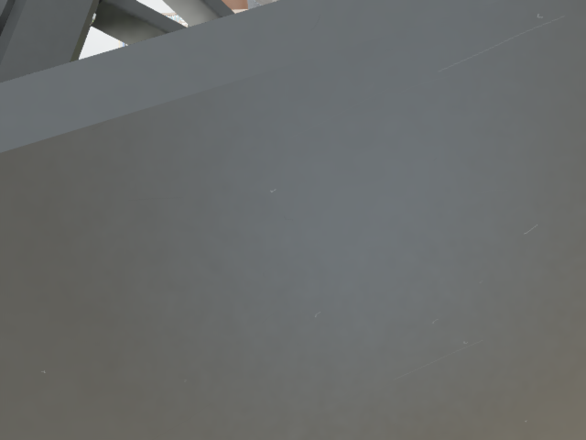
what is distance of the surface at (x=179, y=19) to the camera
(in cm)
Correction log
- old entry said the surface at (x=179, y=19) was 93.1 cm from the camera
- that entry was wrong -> 95.8 cm
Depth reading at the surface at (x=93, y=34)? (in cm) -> 104.9 cm
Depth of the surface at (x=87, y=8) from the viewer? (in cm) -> 53.5 cm
